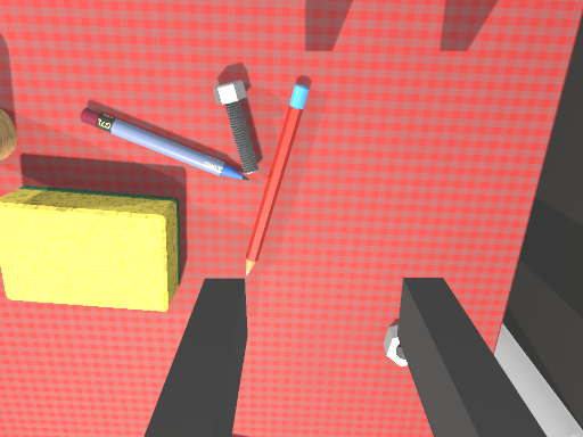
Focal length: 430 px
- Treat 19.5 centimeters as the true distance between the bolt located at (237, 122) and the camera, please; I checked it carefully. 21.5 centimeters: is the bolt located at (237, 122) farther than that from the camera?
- No.
